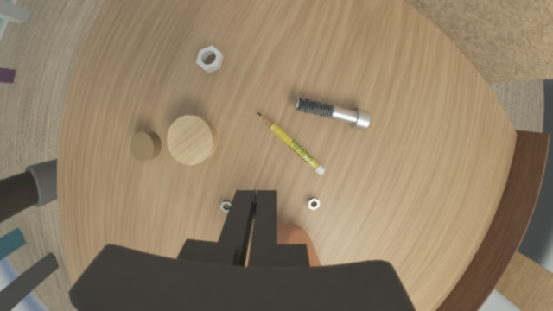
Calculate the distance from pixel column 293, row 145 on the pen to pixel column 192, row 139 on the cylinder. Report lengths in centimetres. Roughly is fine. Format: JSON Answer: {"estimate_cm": 11}
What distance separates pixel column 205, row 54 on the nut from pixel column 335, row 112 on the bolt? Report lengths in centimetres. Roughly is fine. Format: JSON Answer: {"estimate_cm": 16}
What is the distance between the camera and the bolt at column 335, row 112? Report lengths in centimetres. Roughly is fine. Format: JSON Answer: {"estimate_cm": 20}
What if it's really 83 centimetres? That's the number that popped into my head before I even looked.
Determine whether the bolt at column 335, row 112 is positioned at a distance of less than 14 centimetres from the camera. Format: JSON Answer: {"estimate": false}
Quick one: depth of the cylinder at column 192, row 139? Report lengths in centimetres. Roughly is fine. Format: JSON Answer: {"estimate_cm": 19}
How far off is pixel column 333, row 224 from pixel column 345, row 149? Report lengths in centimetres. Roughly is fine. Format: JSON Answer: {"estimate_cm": 10}
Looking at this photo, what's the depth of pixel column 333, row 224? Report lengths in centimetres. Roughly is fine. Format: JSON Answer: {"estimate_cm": 25}
